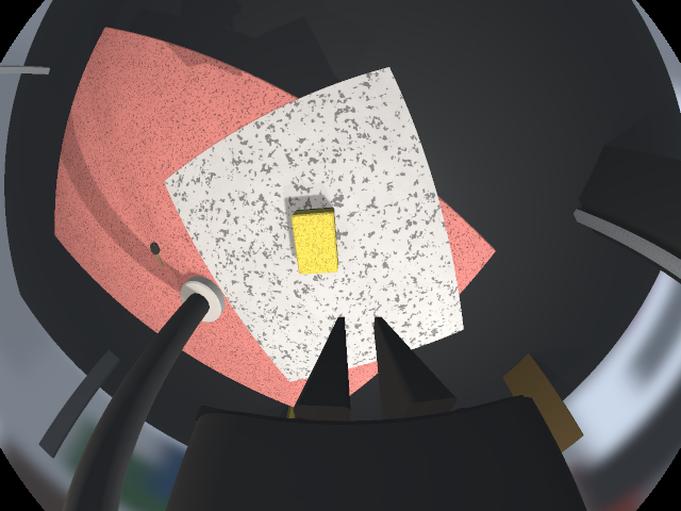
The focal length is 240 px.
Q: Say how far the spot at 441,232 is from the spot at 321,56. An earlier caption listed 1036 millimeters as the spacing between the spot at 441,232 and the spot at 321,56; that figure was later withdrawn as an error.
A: Roughly 1021 millimeters in a straight line.
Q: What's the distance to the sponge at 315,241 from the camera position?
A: About 324 millimeters from the camera.
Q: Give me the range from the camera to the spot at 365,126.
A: Somewhere near 296 millimeters.
